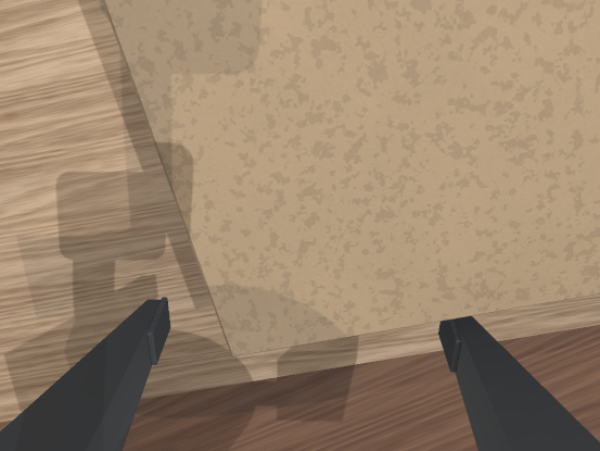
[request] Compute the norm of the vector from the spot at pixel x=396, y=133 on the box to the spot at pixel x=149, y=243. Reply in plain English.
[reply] Straight-line distance, the spot at pixel x=396, y=133 on the box to the spot at pixel x=149, y=243: 137 millimeters.
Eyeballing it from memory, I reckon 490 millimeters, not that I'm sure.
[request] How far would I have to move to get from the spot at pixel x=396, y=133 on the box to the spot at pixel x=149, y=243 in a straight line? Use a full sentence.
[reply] The distance from the spot at pixel x=396, y=133 on the box to the spot at pixel x=149, y=243 is 137 millimeters.
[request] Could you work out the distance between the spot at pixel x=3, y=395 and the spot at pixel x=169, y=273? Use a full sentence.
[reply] The distance from the spot at pixel x=3, y=395 to the spot at pixel x=169, y=273 is 111 millimeters.
